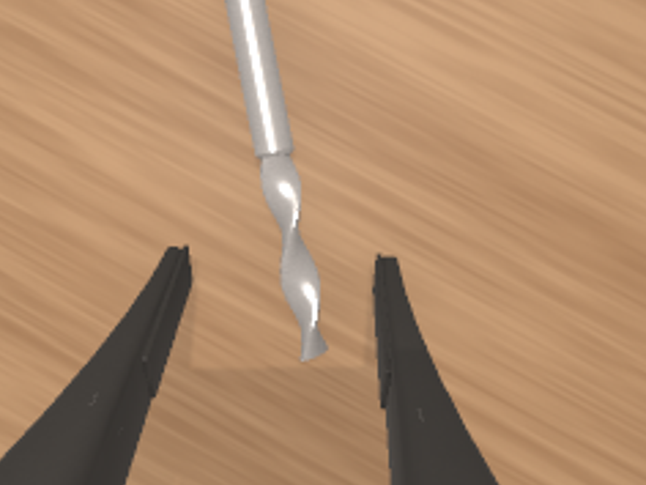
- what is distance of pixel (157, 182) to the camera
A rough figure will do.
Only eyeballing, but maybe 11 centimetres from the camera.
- The camera is 15 centimetres from pixel (157, 182).
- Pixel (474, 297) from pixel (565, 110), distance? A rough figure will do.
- Somewhere around 5 centimetres.
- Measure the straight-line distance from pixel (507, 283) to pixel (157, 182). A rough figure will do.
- Around 9 centimetres.
